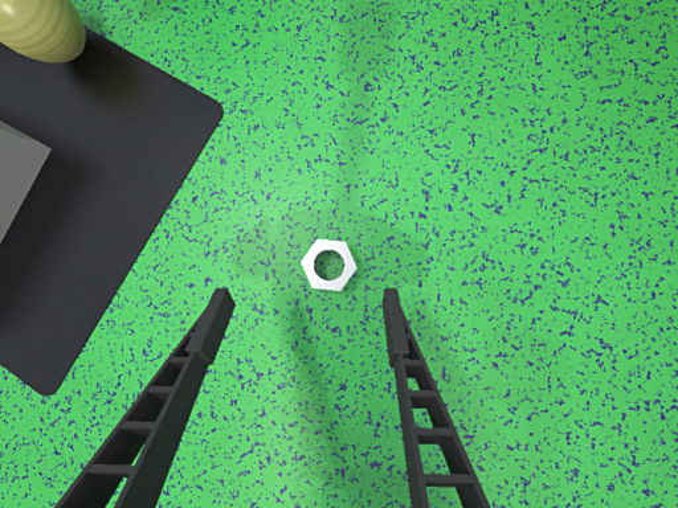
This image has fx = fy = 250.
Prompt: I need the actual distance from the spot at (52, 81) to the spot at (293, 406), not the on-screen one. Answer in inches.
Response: roughly 12.7 inches

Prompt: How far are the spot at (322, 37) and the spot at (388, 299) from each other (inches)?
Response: roughly 8 inches

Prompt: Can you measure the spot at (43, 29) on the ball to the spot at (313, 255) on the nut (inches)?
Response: roughly 9.4 inches

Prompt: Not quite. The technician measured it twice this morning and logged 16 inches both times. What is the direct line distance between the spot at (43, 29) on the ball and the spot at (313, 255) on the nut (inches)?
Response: 16 inches

